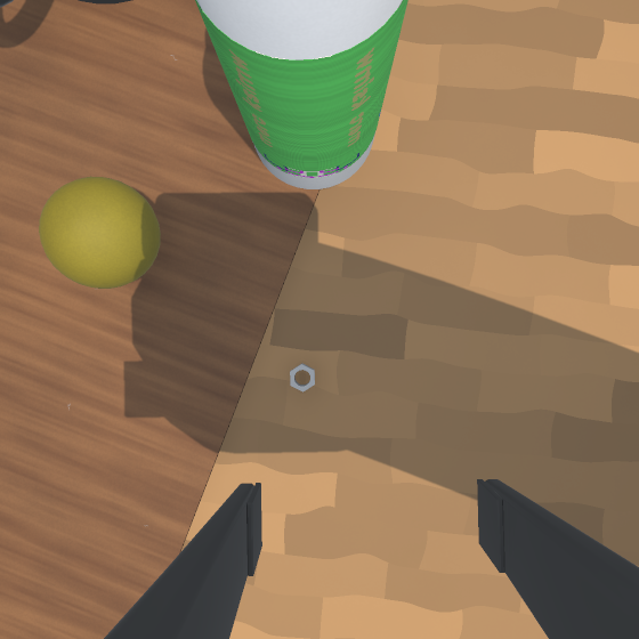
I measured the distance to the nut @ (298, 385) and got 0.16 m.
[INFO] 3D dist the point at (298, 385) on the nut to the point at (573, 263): 0.103 m
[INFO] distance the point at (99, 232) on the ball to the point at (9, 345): 0.066 m
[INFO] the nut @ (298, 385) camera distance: 0.16 m
